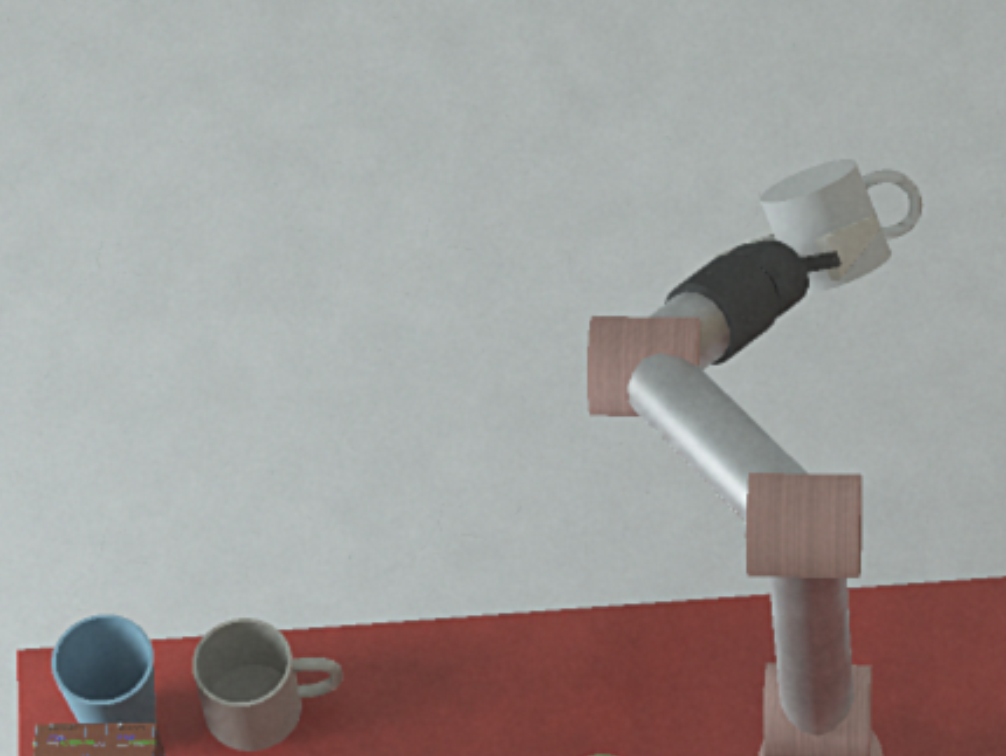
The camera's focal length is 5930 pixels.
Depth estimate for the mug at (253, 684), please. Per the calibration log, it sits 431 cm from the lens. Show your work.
Distance ≈ 431.0 cm (as stated)
No estimate is needed, so the answer is 431.0 cm.
